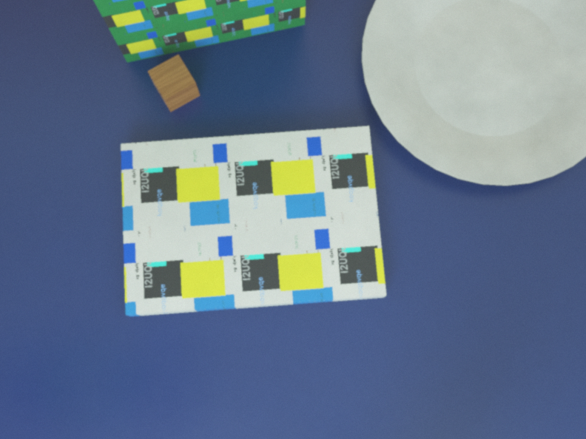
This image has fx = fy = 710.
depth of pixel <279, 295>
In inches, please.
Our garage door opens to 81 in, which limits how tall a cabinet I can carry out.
26.3 in
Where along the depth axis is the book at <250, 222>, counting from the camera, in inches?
26.8 in
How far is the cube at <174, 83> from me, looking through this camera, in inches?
27.4 in
